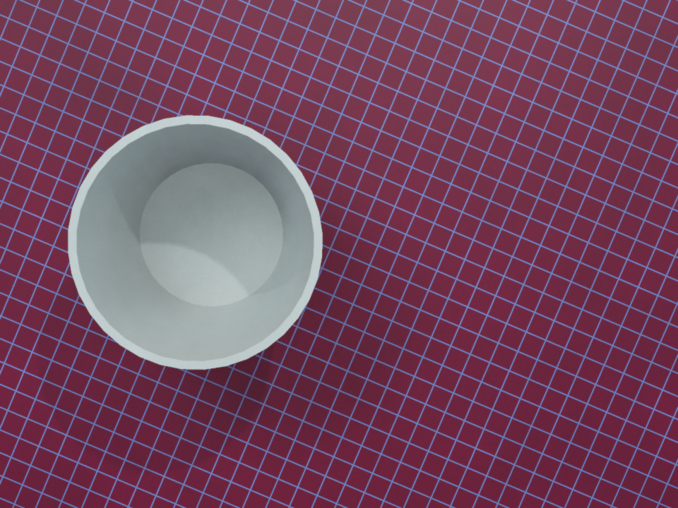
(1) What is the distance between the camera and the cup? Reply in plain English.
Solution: Roughly 0.663 m from the viewpoint.
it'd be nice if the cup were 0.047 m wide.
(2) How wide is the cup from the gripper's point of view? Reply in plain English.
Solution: About 0.089 m.
